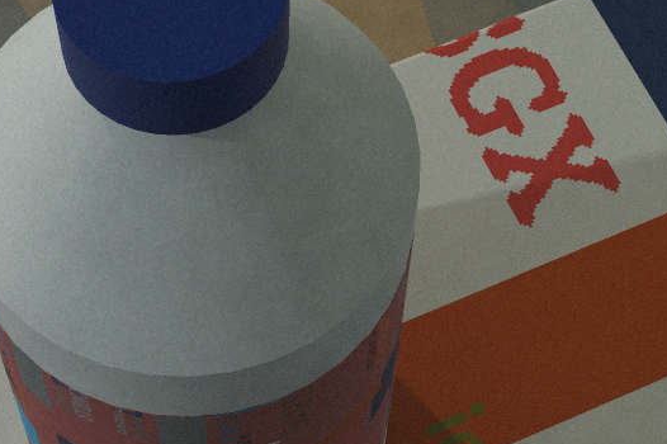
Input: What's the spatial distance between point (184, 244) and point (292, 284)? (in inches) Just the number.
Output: 0.7
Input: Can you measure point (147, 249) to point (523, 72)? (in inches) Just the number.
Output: 6.9
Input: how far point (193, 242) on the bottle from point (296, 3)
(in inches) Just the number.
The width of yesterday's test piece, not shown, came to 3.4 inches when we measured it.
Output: 1.6
